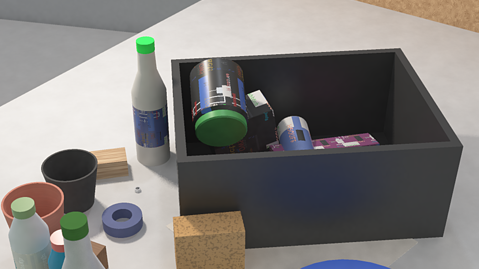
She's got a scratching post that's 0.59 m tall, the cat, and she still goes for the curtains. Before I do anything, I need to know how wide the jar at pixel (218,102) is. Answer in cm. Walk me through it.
Distance from the camera ≈ 111.8 cm
Edges: (191, 104), (246, 99)
Apparent size = sqrt((246 - 191)^2 + (104 - 99)^2) = 55 px
Focal length ≈ 720 px
Physical size = distance from the camera * apparent size / focal length = 111.8 * 55 / 720 = 8.5 cm
